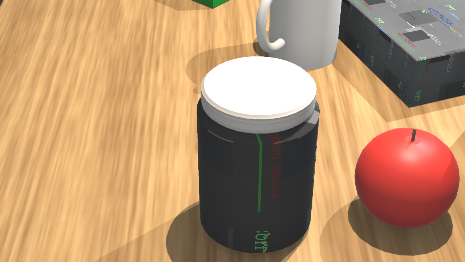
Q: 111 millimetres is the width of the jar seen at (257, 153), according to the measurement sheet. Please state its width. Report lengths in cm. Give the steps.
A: Physical span ~ 11.1 cm (from the question)
There's nothing to calculate: the width is 11.1 cm.
